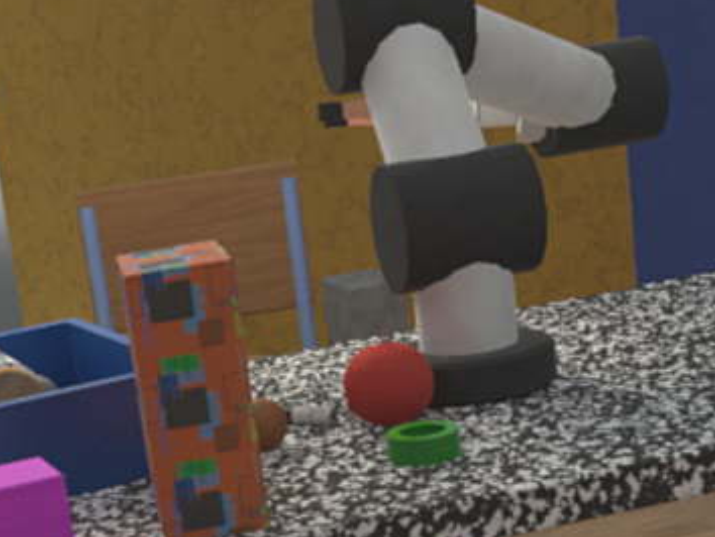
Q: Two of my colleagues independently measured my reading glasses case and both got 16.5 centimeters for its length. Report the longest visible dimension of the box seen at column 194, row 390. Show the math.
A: Distance from the camera ≈ 101.5 cm
Edges: (172, 246), (218, 536)
Span in pixels = √((218 - 172)² + (536 - 246)²) = 294 px
Focal length ≈ 1650 px
Physical span = distance from the camera × span in pixels / focal length = 101.5 × 294 / 1650 = 18.1 cm
